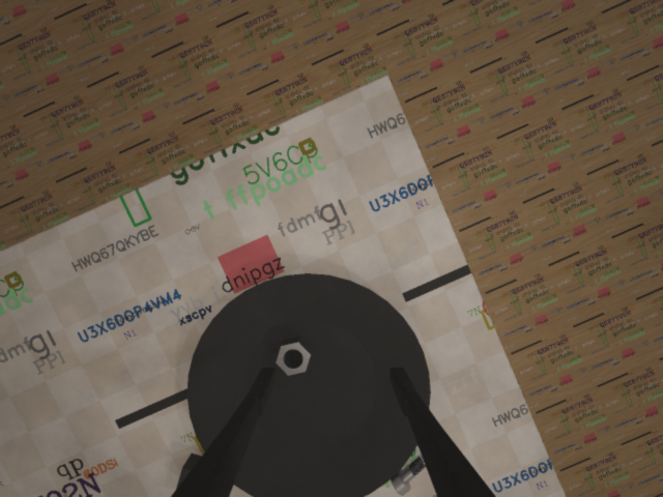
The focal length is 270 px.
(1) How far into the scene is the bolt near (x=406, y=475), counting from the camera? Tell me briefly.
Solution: Somewhere near 28.9 cm.
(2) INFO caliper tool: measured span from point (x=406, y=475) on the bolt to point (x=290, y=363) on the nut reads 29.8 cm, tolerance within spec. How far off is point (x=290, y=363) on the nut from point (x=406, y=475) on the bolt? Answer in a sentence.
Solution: I get 29.8 cm.
